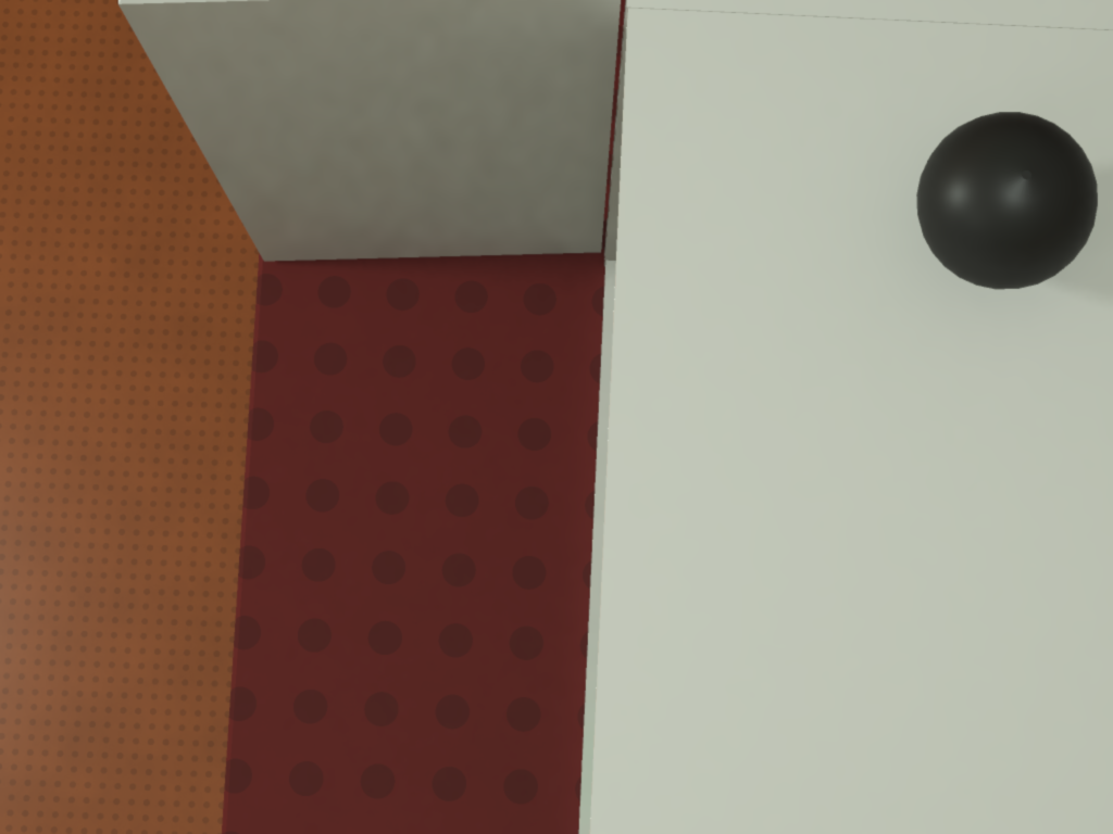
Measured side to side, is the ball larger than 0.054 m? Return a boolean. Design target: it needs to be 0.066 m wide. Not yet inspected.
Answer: false
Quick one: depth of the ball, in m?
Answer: about 0.469 m
